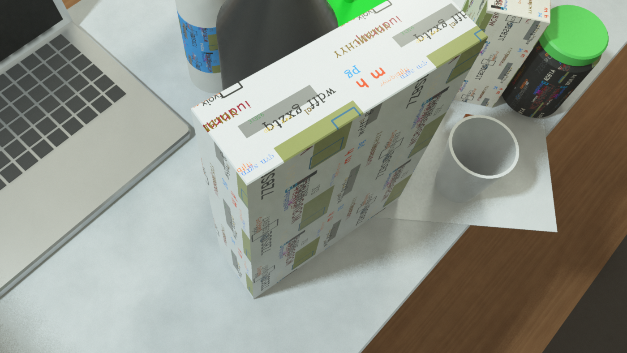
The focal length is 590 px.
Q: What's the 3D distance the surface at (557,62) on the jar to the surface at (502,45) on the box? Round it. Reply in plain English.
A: Looks like 0.06 meters.
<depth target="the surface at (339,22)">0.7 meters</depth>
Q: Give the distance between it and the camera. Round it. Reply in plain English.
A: The depth is 0.7 meters.
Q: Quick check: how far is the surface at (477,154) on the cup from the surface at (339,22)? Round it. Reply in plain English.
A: Straight line: 0.23 meters.
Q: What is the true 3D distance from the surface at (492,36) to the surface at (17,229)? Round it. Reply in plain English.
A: Straight line: 0.5 meters.
